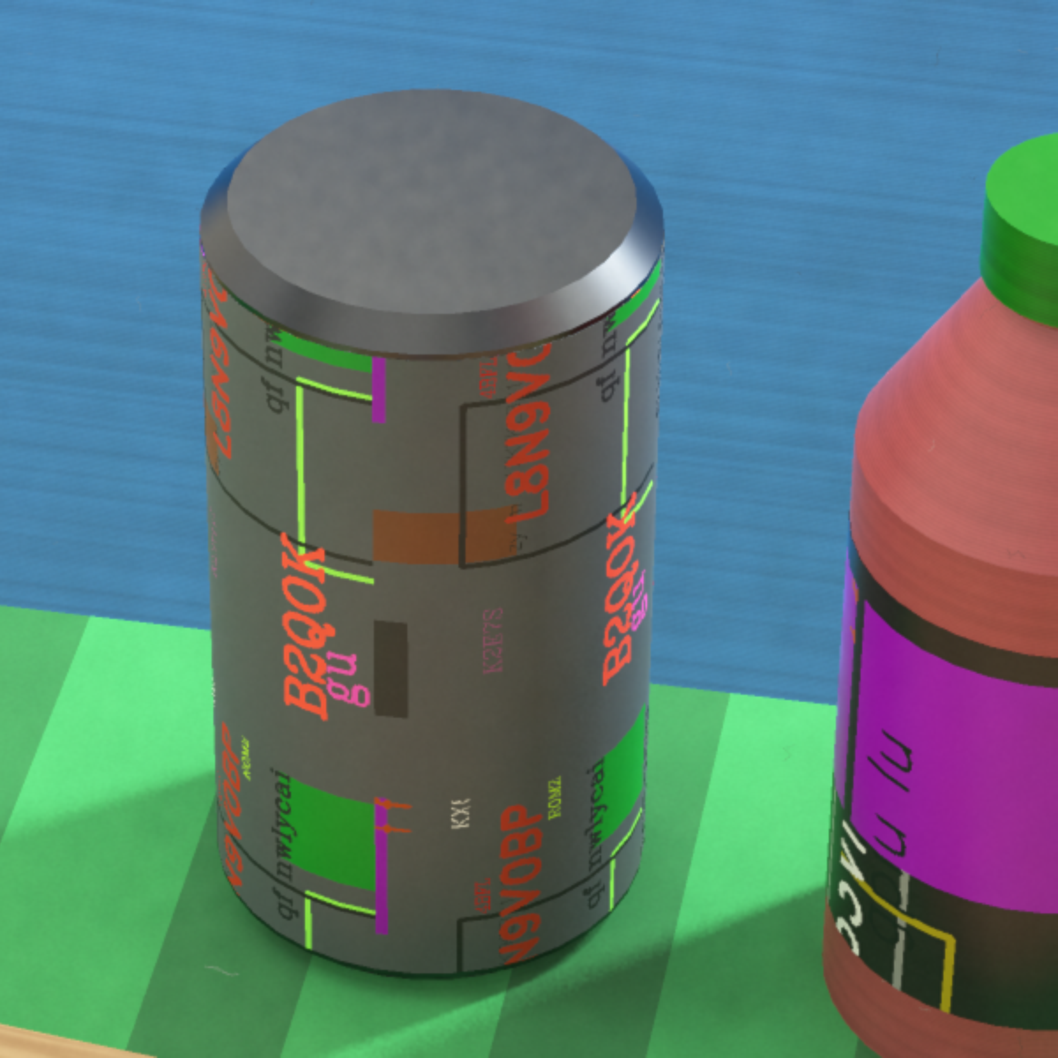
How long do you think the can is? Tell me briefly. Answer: Around 13.3 centimeters, longest side.
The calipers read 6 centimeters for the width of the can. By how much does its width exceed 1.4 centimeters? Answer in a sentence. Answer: That would be 4.6 centimeters.
